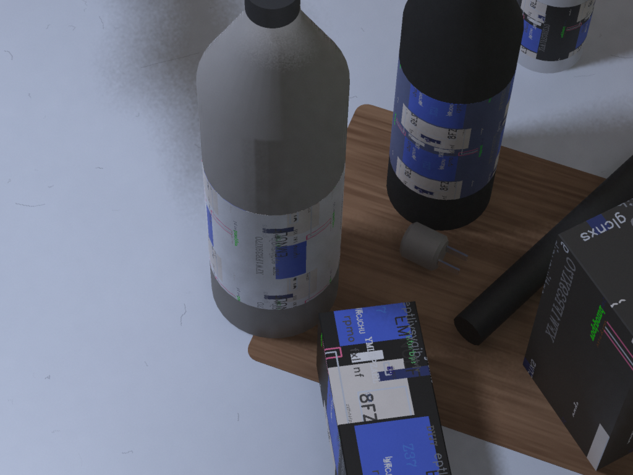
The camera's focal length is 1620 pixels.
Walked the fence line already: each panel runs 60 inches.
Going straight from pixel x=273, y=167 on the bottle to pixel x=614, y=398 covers 10 inches.
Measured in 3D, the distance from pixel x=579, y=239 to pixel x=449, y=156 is 6 inches.
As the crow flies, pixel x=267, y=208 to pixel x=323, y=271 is 4 inches.
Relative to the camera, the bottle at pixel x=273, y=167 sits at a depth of 36 inches.
